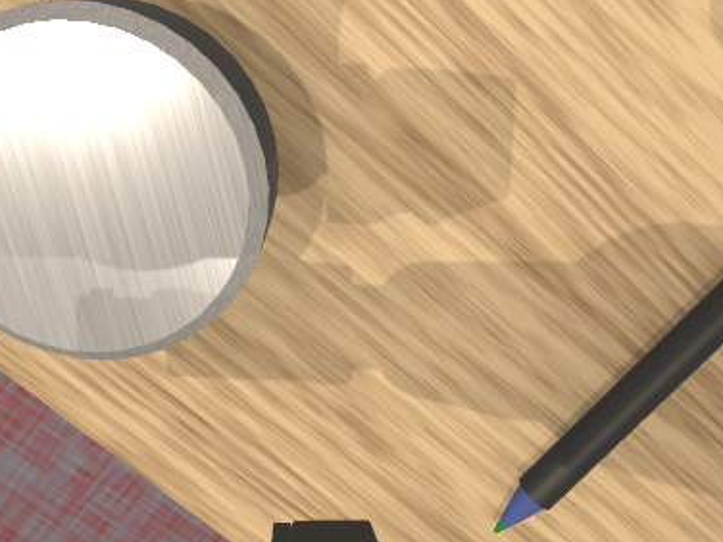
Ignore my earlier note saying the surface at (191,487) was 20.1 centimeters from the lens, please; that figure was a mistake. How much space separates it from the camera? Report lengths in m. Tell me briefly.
It's 0.257m away.
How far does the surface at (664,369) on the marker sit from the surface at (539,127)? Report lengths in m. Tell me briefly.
About 0.073m apart.
